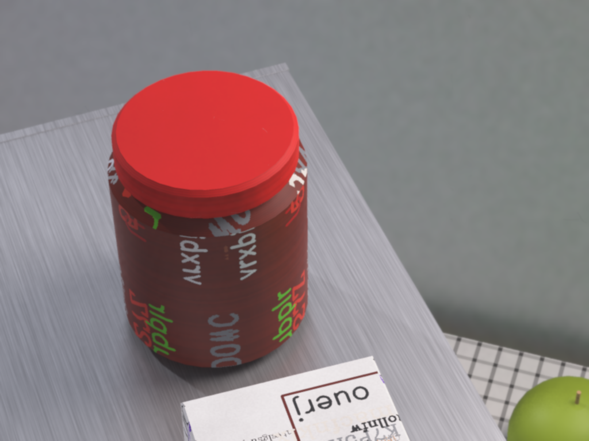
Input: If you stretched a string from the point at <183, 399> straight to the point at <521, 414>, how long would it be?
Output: 14 inches.
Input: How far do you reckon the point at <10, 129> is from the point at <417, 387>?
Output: 20.8 inches.
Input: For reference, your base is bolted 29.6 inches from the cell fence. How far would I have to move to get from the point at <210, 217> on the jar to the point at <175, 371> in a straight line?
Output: 3.6 inches.
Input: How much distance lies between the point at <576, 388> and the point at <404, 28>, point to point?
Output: 9.4 inches.
